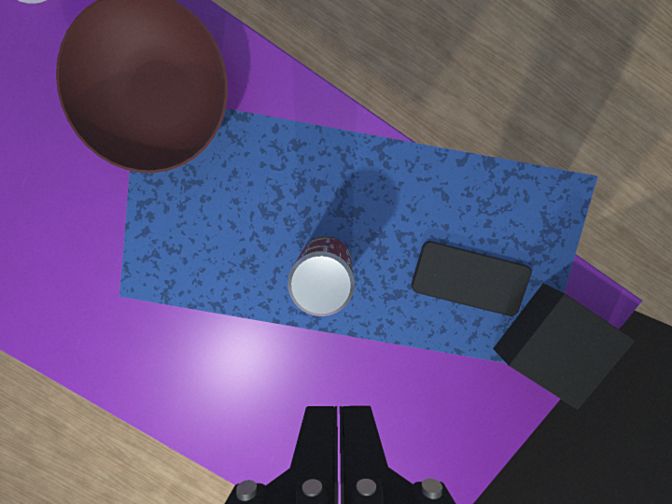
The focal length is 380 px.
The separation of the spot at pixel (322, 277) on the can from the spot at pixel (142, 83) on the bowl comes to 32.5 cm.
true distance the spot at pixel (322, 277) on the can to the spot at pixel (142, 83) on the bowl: 32.5 cm
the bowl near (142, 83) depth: 45.6 cm
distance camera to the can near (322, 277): 37.2 cm
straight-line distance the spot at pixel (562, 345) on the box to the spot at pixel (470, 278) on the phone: 12.9 cm
